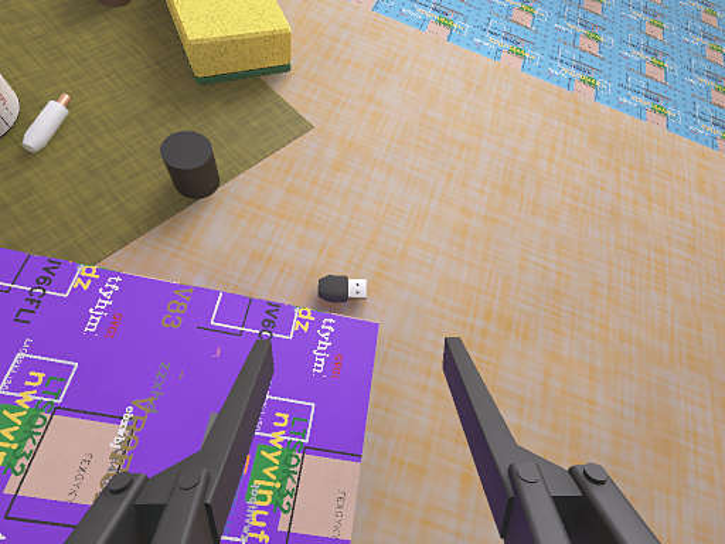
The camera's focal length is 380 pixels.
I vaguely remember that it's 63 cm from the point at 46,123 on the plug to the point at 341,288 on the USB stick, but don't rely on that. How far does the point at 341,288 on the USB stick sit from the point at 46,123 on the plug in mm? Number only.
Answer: 212
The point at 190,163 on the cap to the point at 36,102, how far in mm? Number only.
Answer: 132
